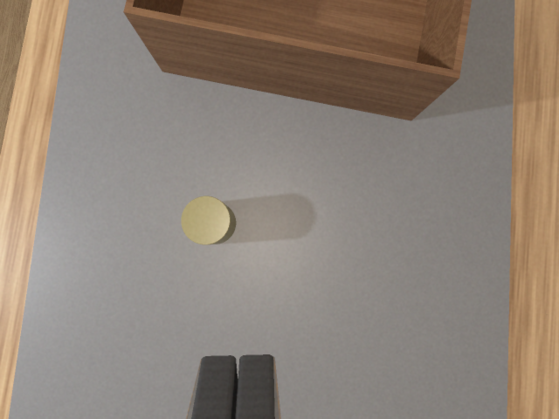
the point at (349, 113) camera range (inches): 11
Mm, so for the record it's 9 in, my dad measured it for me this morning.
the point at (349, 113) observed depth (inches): 9
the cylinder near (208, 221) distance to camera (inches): 7
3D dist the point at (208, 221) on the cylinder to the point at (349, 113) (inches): 5
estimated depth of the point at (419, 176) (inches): 9
